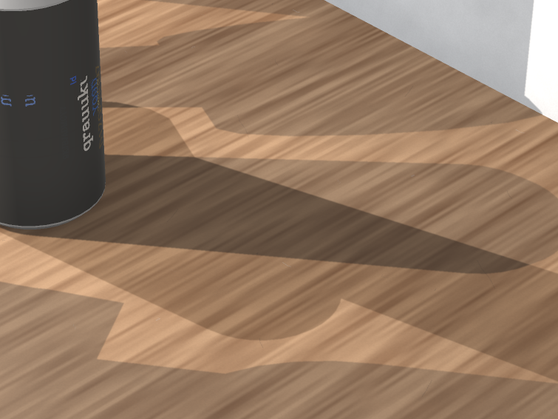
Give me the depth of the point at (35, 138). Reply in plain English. About 77.6 centimetres.
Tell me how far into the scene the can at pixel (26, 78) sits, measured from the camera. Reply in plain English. 75.8 centimetres from the camera.
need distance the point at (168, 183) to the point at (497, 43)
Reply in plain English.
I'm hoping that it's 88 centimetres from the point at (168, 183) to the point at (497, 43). About 18.6 centimetres apart.
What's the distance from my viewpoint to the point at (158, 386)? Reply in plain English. Estimated at 72.7 centimetres.
